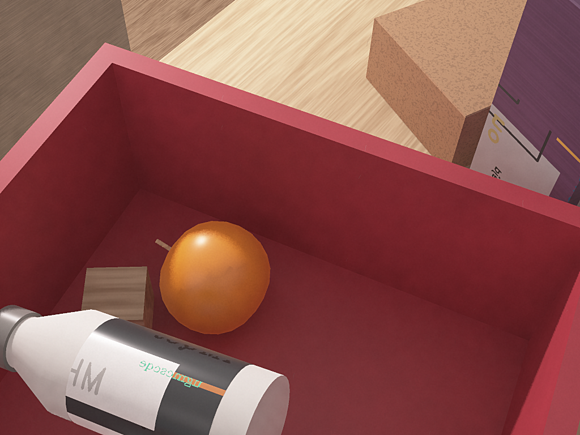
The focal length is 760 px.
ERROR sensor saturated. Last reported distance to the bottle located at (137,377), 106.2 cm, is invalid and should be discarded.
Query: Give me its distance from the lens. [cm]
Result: It's roughly 32.2 cm from the lens.
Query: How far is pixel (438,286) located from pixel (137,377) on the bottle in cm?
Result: They're about 21.2 cm apart.
